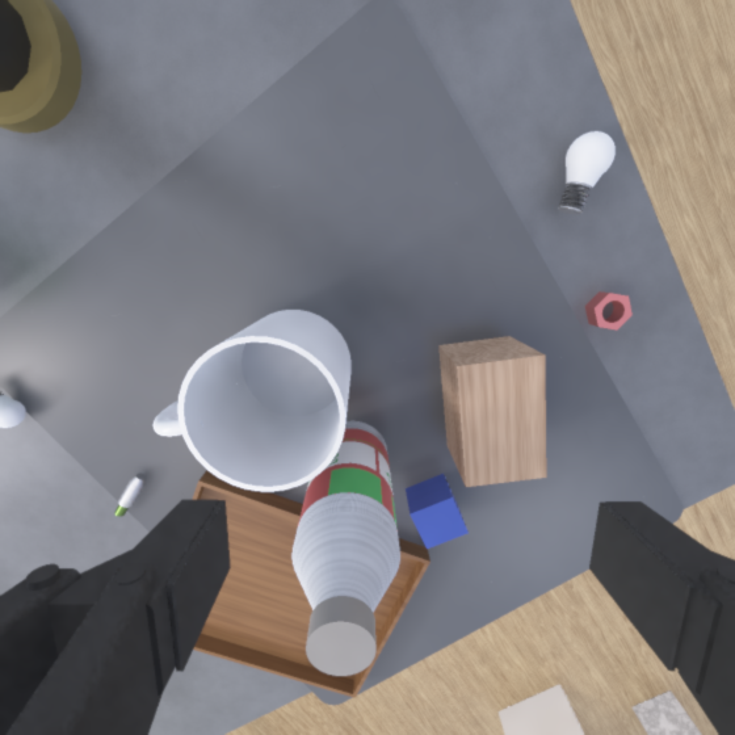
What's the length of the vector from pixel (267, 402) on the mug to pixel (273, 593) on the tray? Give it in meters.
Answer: 0.193
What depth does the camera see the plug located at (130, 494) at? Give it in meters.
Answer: 0.331
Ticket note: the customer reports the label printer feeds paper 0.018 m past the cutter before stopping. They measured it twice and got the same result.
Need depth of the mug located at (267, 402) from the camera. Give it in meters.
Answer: 0.319
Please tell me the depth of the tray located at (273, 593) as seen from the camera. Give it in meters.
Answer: 0.372
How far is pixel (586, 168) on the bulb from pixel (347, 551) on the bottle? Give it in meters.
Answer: 0.277
